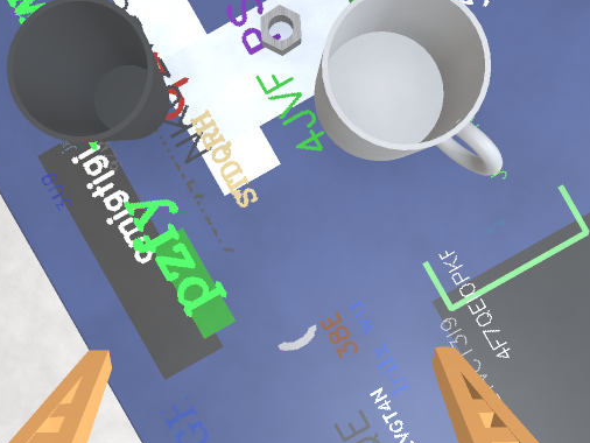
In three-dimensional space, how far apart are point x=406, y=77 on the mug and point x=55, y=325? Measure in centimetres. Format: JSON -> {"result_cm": 105.9}
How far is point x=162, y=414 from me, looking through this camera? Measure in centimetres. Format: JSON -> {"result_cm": 37.5}
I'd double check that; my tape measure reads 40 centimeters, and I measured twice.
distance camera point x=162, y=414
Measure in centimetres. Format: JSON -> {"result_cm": 40}
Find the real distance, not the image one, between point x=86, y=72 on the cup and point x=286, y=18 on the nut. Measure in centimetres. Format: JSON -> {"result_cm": 14}
